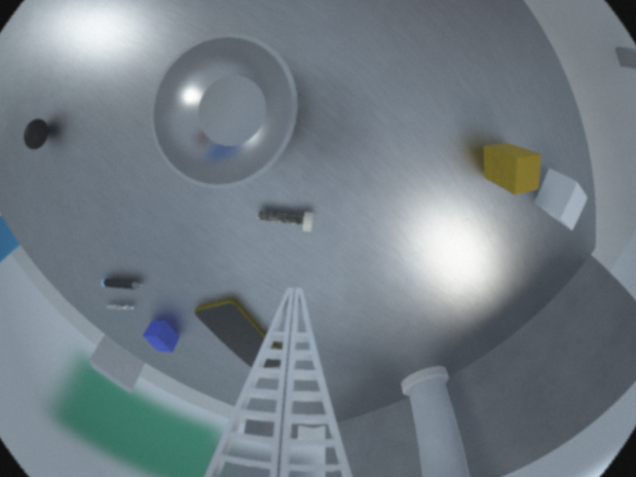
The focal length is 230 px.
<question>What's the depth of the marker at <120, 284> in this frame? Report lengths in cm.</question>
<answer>22.5</answer>
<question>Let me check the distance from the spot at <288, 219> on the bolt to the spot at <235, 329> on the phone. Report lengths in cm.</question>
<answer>16.6</answer>
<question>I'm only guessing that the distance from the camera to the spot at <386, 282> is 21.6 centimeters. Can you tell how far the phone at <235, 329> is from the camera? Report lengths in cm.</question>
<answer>25.6</answer>
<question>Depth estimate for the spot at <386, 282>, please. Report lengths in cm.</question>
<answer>22.6</answer>
